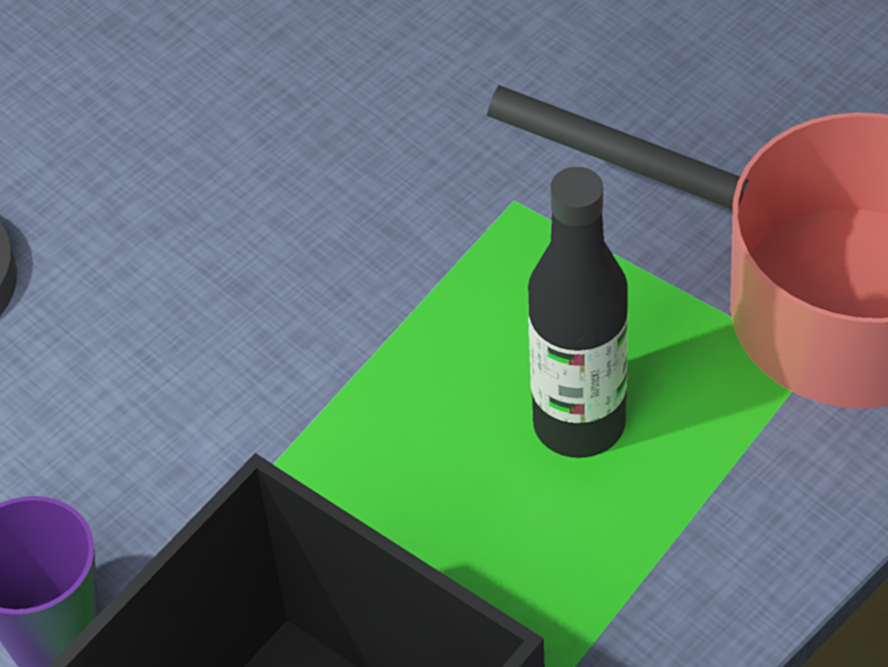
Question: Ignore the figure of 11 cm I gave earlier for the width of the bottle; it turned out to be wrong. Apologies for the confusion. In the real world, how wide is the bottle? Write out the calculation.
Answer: Depth ≈ 148.7 cm
Edges: (529, 312), (627, 312)
Span in pixels = 627 - 529 = 98 px
Focal length ≈ 2510 px
Real span = depth · span in pixels / focal length = 148.7 · 98 / 2510 = 5.8 cm
